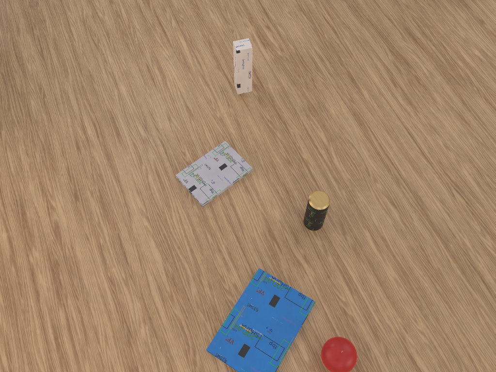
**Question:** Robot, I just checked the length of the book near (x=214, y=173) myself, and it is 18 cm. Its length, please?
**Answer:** 18 cm

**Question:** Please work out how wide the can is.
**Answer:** 5 cm

